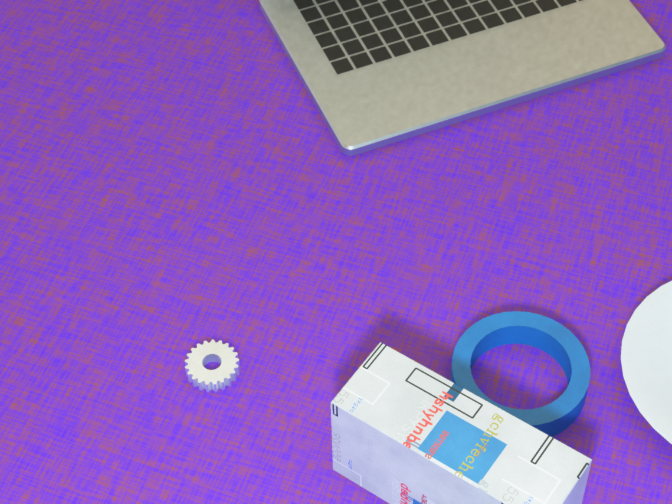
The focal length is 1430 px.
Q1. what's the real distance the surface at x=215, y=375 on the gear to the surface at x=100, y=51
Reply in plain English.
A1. roughly 393 mm

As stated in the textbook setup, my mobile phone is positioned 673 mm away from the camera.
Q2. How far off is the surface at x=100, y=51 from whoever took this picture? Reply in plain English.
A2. 1337 mm, roughly.

